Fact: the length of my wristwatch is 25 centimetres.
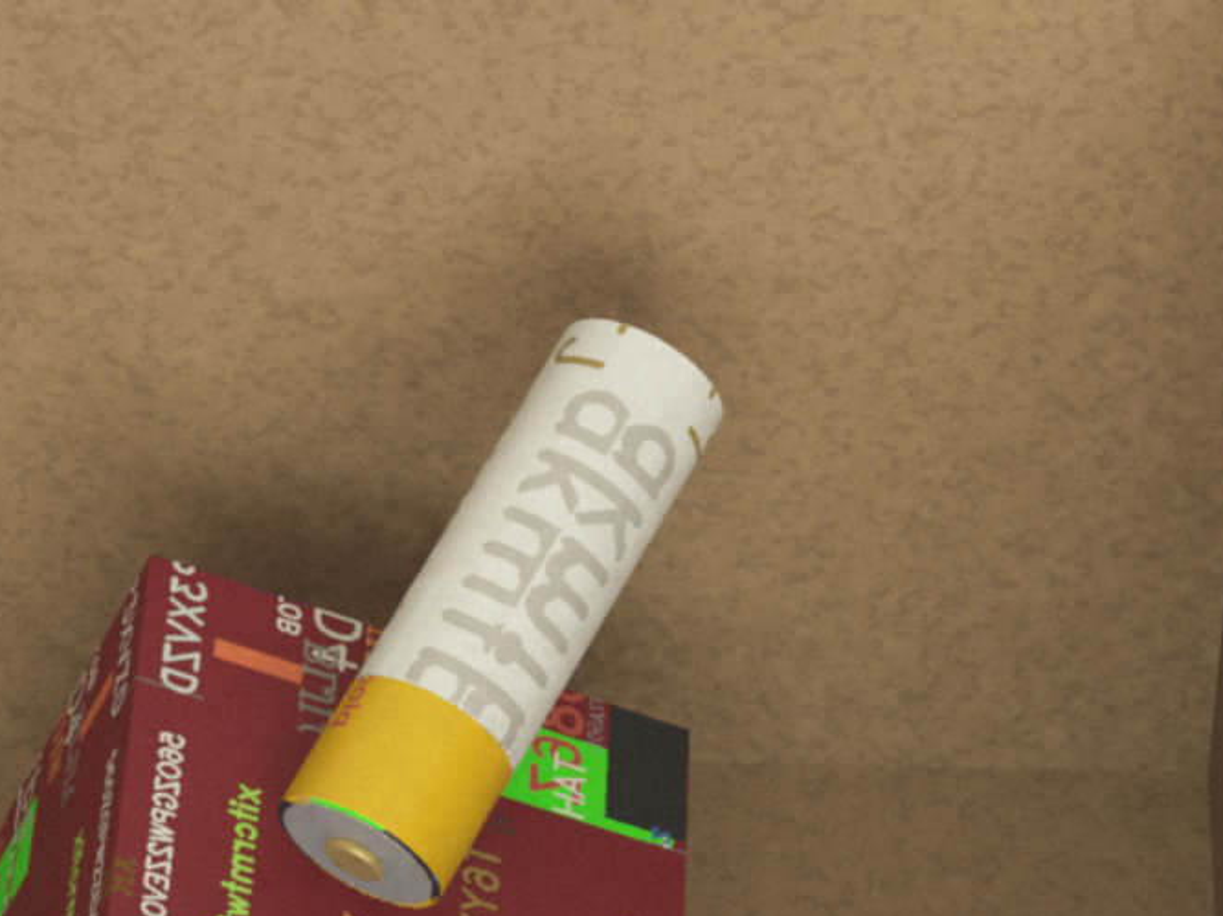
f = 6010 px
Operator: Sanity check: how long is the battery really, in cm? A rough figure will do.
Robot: 7 centimetres
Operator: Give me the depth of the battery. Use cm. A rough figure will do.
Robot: 68 centimetres
